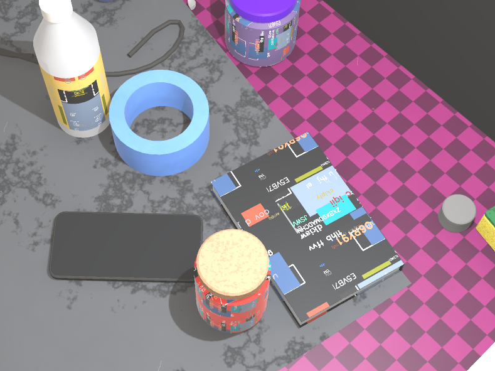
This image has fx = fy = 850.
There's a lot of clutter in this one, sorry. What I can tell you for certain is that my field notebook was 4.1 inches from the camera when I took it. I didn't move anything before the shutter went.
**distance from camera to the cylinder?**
35.5 inches

